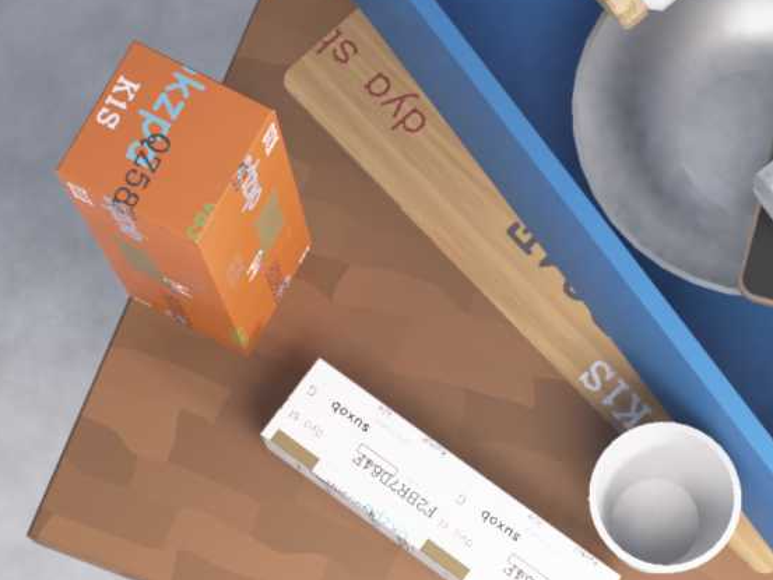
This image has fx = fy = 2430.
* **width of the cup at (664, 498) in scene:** 3 inches
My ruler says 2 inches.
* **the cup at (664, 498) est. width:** 2 inches
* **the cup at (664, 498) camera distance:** 34 inches
